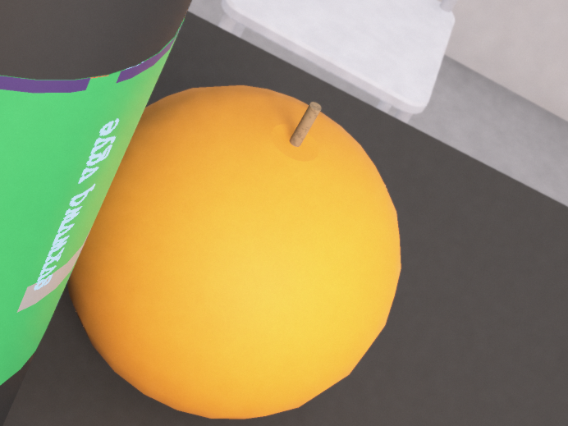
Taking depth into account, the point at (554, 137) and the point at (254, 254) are 316.8 centimetres apart.
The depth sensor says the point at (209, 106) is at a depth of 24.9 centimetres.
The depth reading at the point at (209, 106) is 24.9 centimetres.
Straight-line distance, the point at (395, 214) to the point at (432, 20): 233 centimetres.
